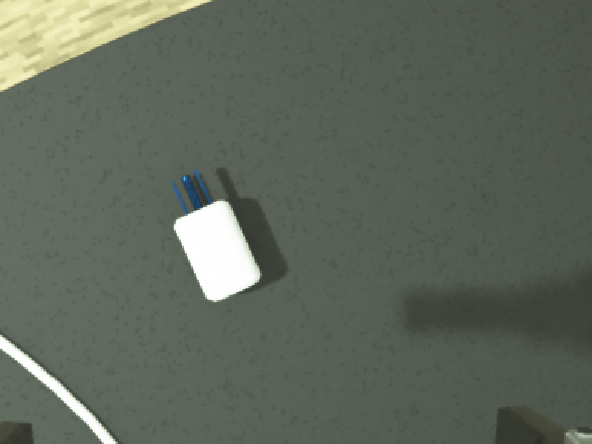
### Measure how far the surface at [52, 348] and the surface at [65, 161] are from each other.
Approx. 4 inches

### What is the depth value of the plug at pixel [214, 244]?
Approx. 11.8 inches

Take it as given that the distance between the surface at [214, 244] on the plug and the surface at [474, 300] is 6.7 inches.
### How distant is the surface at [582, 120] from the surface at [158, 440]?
Approx. 13.5 inches

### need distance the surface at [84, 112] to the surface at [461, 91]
Approx. 8.9 inches

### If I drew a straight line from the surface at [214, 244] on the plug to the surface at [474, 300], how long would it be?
6.7 inches

